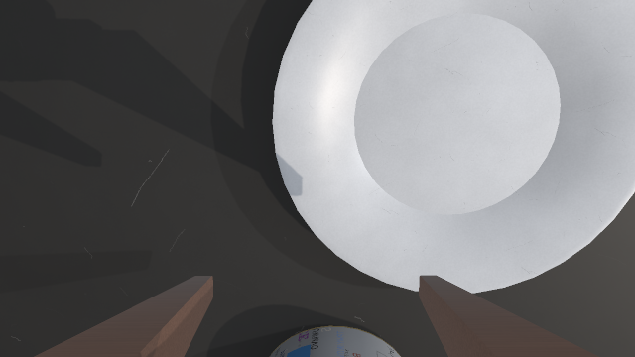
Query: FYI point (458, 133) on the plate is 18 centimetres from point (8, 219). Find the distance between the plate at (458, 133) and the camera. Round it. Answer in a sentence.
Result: The plate at (458, 133) is at a depth of 16 centimetres.
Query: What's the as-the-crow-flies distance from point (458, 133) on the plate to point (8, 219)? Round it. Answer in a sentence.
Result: The vector from point (458, 133) on the plate to point (8, 219) has a length of 18 centimetres.
